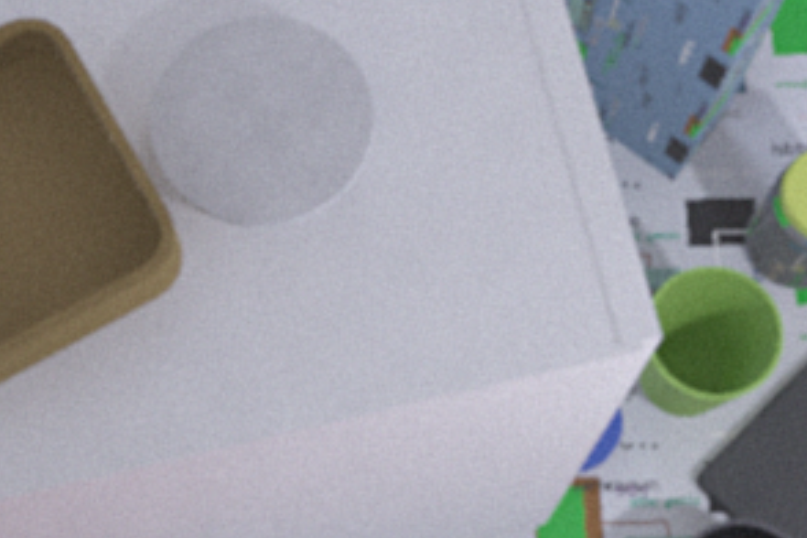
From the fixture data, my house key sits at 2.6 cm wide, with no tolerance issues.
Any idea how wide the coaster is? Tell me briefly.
In reality, the coaster is 8.6 cm wide.
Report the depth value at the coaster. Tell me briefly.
The depth of the coaster is 65.3 cm.
